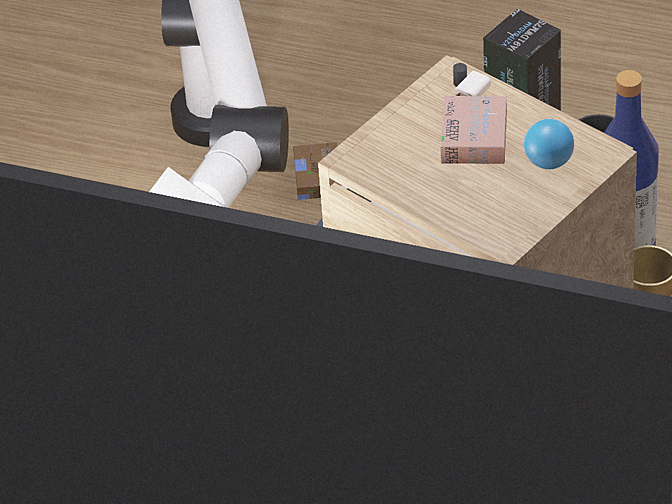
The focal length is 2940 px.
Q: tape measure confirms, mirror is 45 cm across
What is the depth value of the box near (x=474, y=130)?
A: Approx. 334 cm
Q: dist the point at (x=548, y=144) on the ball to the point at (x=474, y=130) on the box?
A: Approx. 10 cm
